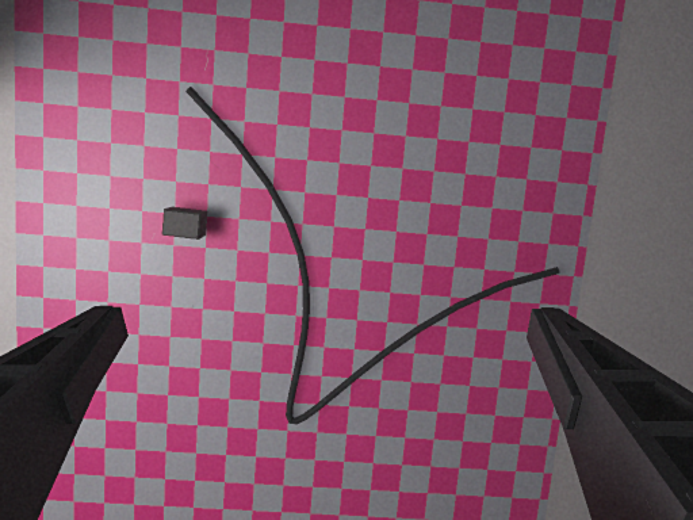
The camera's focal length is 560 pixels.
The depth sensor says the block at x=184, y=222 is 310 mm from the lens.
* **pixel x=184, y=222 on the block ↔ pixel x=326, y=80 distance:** 113 mm
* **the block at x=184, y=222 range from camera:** 310 mm
